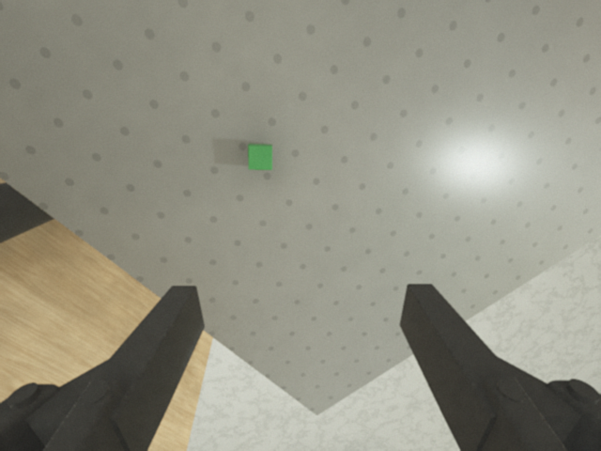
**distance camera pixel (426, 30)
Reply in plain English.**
It's 220 mm away.

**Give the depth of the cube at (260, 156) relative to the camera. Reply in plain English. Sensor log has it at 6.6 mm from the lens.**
It looks closer to 220 mm, so I'd double-check that 6.6 mm.

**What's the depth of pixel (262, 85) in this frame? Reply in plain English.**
Depth: 218 mm.

